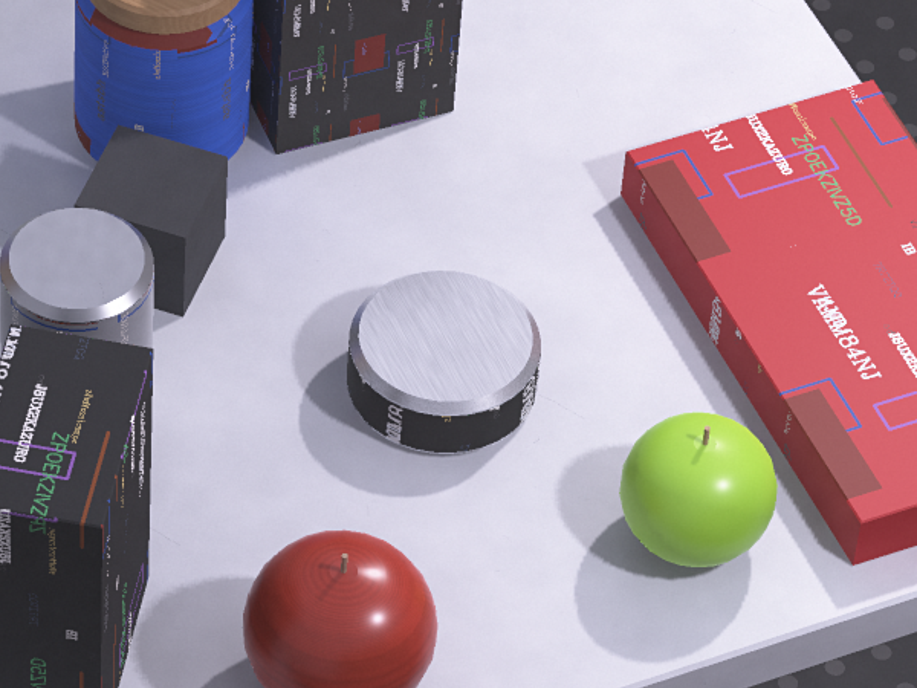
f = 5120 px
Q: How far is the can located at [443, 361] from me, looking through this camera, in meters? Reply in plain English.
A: The depth of the can located at [443, 361] is 2.3 metres.
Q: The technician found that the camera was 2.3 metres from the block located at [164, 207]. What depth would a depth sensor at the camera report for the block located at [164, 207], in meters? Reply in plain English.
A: The camera is separated from the block located at [164, 207] by 2.3 metres.
